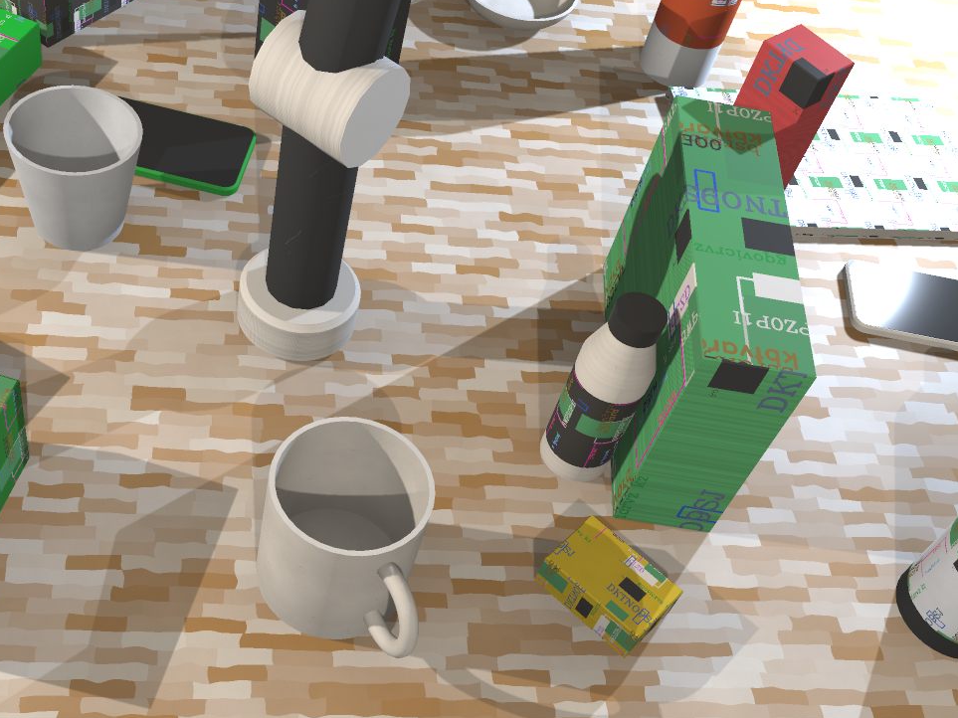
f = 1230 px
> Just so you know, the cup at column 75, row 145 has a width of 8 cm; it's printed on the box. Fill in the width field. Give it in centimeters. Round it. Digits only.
8
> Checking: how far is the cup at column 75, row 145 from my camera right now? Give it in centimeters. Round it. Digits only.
81
